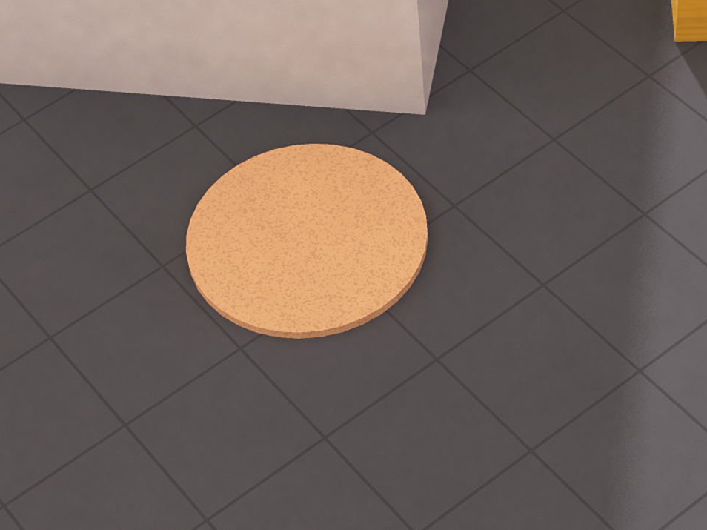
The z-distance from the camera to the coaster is 74.2 centimetres.
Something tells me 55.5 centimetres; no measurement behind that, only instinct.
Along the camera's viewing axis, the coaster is 74.2 centimetres out.
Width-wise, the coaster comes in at 9.7 centimetres.
